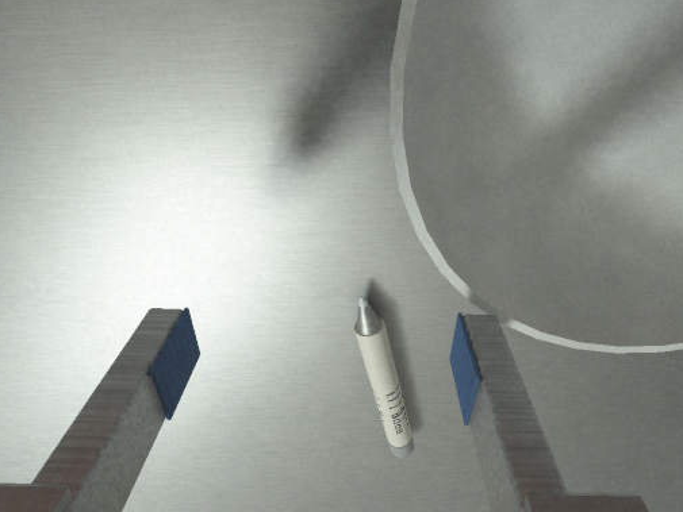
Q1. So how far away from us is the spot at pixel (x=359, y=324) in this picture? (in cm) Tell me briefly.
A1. The depth of the spot at pixel (x=359, y=324) is 18.4 cm.

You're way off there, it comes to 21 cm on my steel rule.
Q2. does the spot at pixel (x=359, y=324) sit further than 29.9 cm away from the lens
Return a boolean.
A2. false

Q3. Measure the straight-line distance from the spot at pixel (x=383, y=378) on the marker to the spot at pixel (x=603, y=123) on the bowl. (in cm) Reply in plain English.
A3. Straight-line distance, the spot at pixel (x=383, y=378) on the marker to the spot at pixel (x=603, y=123) on the bowl: 16 cm.

